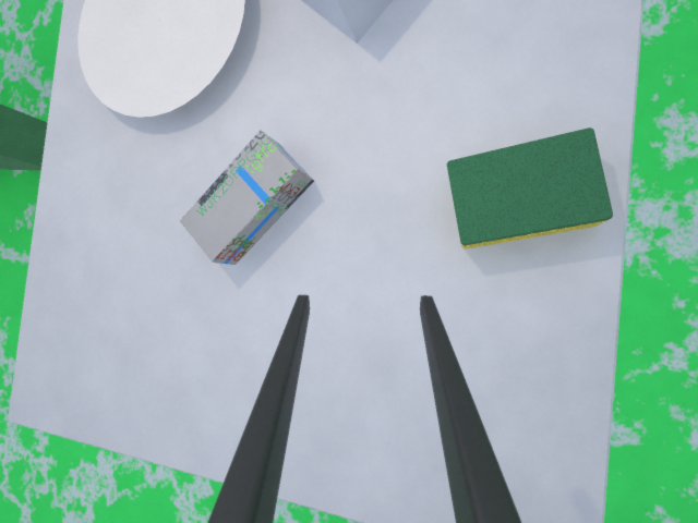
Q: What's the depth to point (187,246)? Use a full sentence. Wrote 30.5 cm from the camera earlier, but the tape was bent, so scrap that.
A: The range from the camera to point (187,246) is 39.4 cm.
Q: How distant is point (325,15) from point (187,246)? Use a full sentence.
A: Going straight from point (187,246) to point (325,15) covers 24.5 cm.
